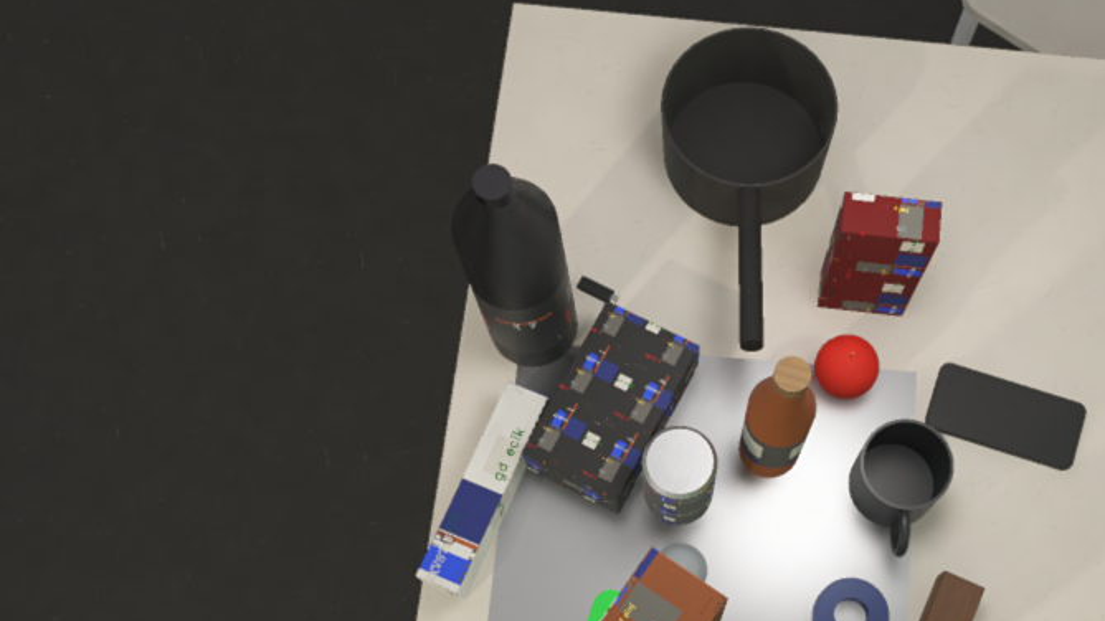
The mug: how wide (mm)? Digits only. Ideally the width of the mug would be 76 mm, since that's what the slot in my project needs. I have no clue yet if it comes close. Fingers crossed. 85
